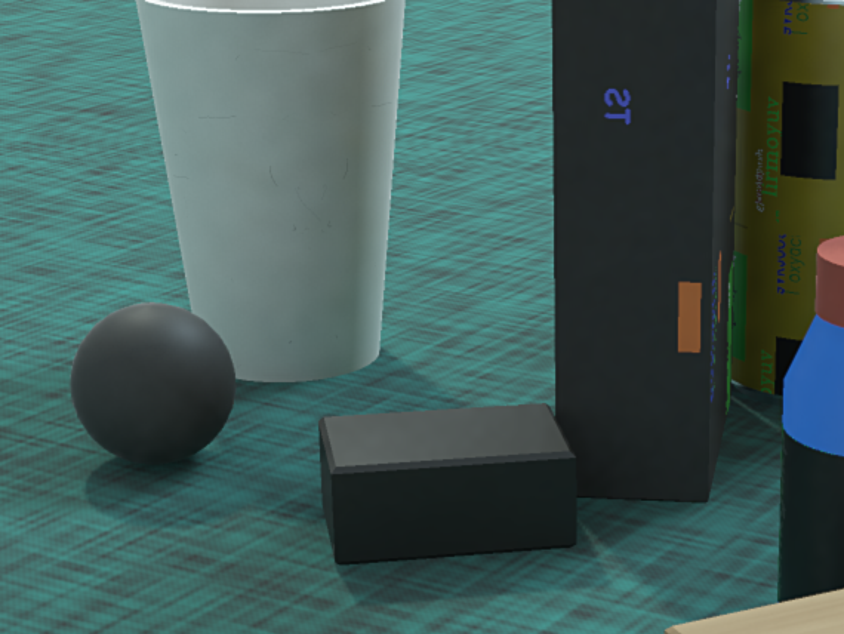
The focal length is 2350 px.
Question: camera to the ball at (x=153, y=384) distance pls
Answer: 602 millimetres.

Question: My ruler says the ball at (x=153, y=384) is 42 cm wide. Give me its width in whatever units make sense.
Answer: Roughly 42 millimetres. The 42 cm figure must have the wrong number or unit.

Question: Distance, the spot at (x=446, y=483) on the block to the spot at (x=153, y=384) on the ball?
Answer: 92 millimetres.

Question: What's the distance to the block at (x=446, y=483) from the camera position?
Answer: 563 millimetres.

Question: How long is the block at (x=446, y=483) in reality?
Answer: 61 millimetres.

